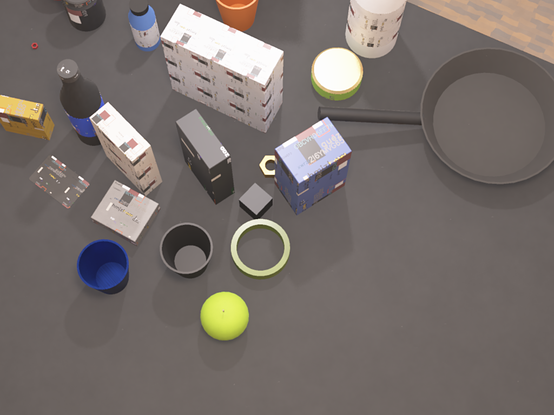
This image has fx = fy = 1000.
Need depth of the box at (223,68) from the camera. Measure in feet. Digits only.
4.9
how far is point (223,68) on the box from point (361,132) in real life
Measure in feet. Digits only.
0.9
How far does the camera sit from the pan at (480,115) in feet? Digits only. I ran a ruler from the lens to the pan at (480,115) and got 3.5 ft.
3.5
